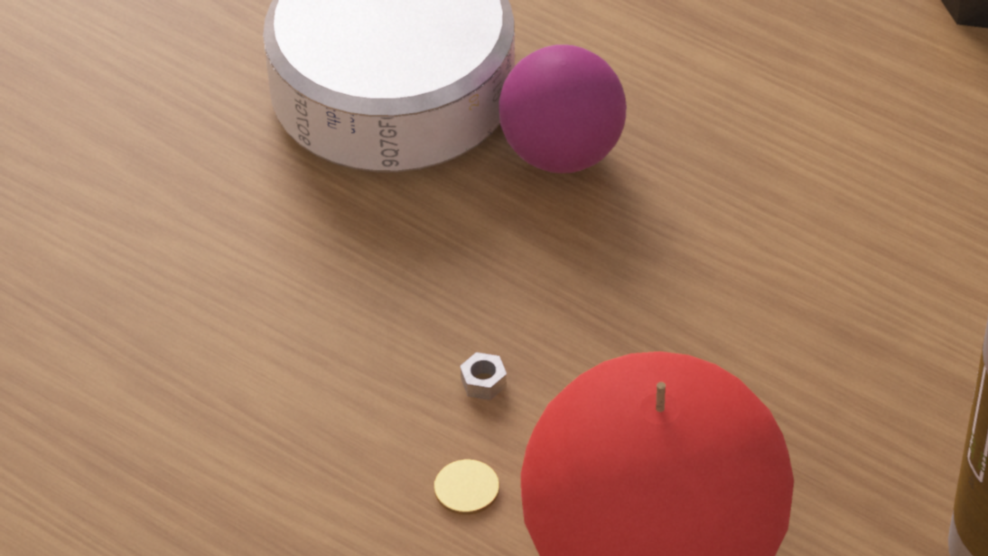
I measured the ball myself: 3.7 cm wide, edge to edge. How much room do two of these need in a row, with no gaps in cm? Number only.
7.4
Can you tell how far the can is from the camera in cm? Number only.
78.8
